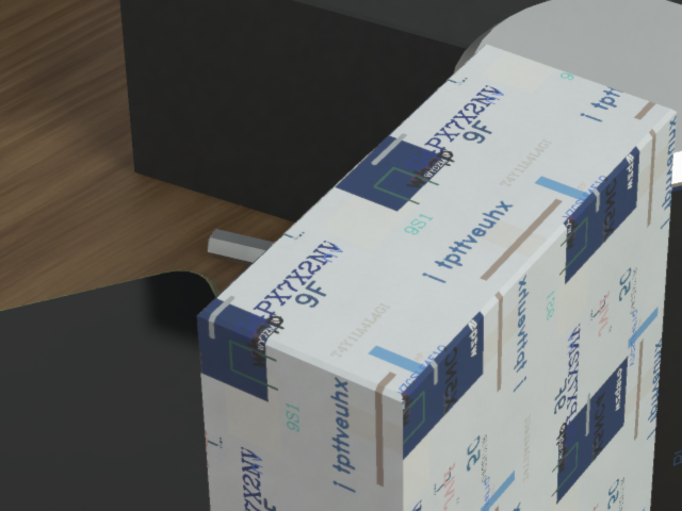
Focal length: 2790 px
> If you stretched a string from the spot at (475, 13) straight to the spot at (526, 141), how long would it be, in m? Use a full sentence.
The direct distance between the spot at (475, 13) and the spot at (526, 141) works out to 0.195 meters.
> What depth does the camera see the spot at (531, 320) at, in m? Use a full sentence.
The spot at (531, 320) is at a depth of 0.464 meters.
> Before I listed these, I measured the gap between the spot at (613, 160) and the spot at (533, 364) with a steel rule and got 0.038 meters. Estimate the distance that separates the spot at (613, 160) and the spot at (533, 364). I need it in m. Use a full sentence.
As the crow flies, the spot at (613, 160) to the spot at (533, 364) is 0.038 meters.
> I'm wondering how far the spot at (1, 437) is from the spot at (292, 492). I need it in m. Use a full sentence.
Measured point to point, the spot at (292, 492) and the spot at (1, 437) are 0.207 meters apart.
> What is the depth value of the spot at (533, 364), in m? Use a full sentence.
Measured from the camera, the spot at (533, 364) is 0.474 meters away.
